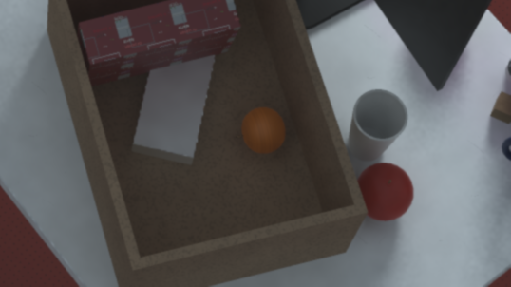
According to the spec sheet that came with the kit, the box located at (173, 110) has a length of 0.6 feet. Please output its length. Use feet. 0.6 feet.
